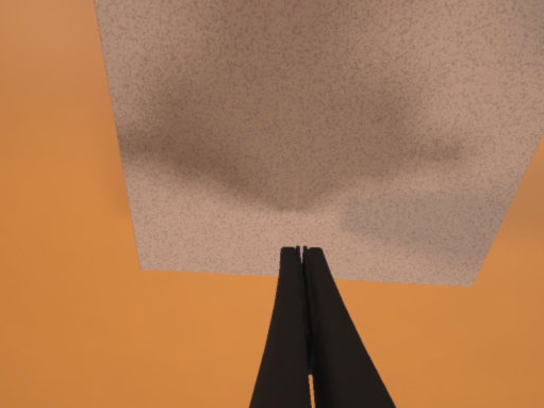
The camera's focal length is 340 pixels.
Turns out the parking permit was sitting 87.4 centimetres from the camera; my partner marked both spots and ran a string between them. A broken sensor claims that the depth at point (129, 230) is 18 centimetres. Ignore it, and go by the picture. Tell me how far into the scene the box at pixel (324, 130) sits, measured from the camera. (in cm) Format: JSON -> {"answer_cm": 13.4}
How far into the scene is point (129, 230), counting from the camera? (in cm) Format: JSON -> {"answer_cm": 20.4}
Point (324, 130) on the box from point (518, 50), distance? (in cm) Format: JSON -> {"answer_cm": 7.1}
